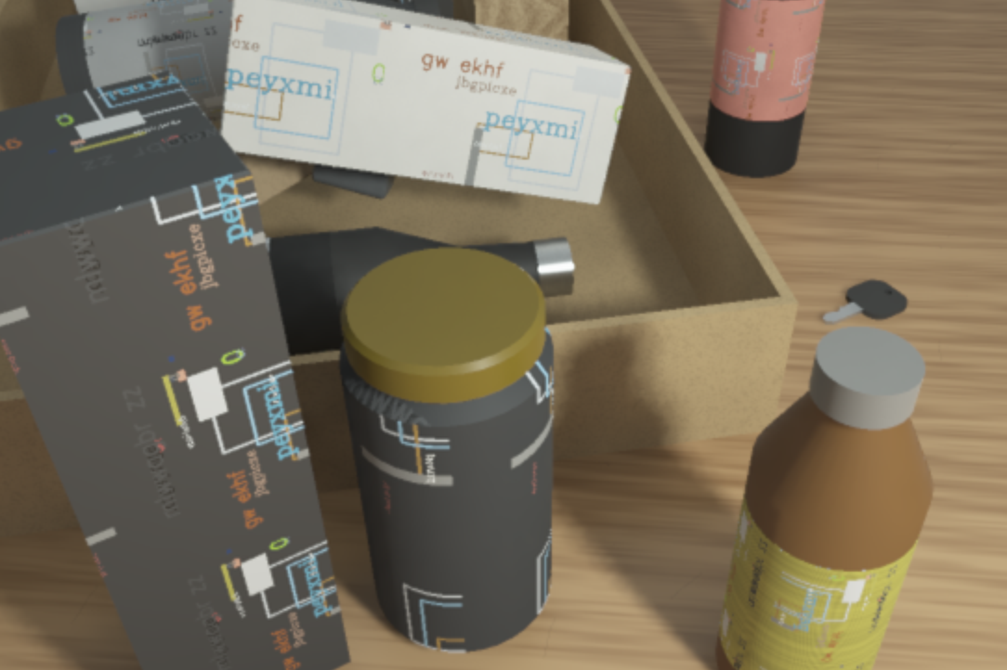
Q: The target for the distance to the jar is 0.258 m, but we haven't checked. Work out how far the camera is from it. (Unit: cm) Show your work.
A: Physical size ≈ 6.5 cm
Opposite edges: (353, 450), (550, 450)
Size in the image = 550 - 353 = 197 px
Focal length ≈ 1050 px
Distance from the camera = focal length × physical size / size in the image = 1050 × 6.5 / 197 = 34.6 cm
